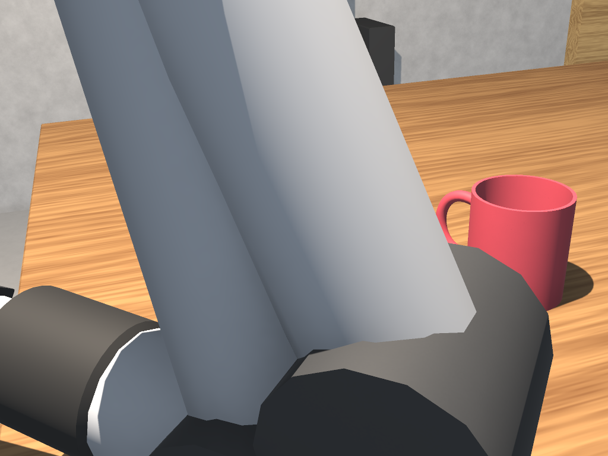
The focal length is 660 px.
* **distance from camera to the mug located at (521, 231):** 52 cm
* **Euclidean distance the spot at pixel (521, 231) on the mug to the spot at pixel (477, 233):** 4 cm
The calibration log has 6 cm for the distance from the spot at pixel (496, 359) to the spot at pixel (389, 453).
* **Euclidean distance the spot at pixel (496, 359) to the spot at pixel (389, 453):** 6 cm
